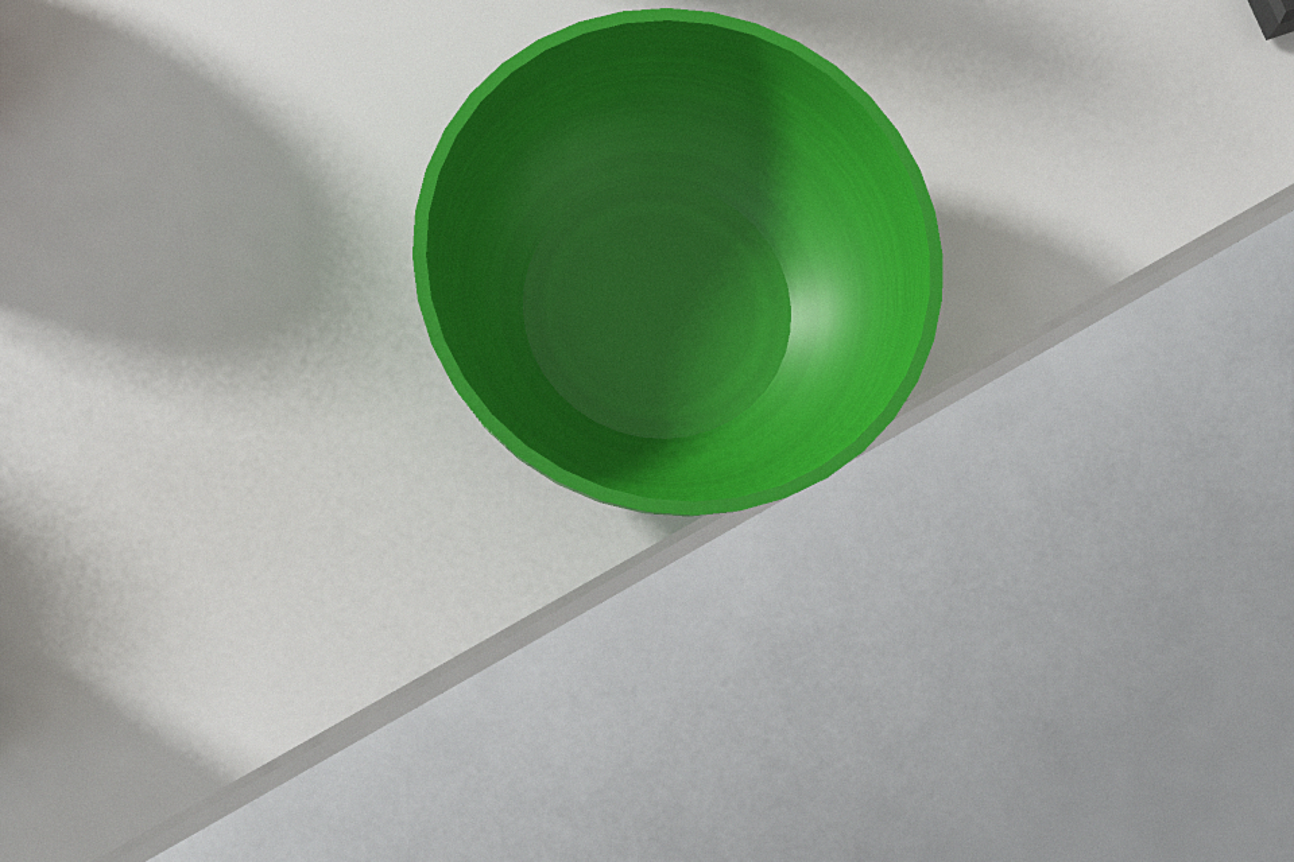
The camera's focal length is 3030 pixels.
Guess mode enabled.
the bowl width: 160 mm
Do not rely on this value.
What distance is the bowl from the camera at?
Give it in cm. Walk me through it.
True size ~ 11.7 cm
Opposite edges: (426, 324), (930, 198)
Size in pixels = sqrt((930 - 426)**2 + (324 - 198)**2) = 520 px
Distance from the camera = focal length * true size / size in pixels = 3030 * 11.7 / 520 = 68.2 cm
